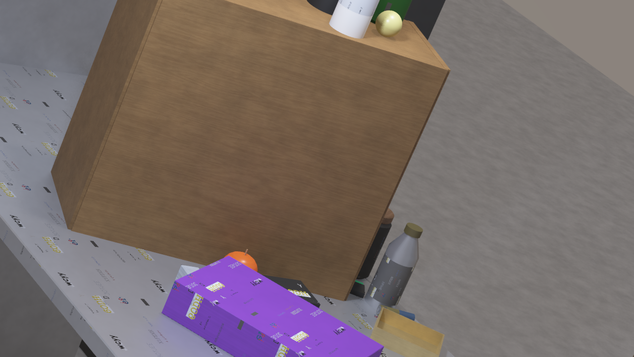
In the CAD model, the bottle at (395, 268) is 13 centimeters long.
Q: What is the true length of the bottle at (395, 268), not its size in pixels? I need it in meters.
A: The stated value is 0.13 m.
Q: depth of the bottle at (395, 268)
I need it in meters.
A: 2.92 m from the camera.
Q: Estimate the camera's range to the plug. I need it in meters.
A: The camera is 2.96 m from the plug.
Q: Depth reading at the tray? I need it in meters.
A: 2.89 m.
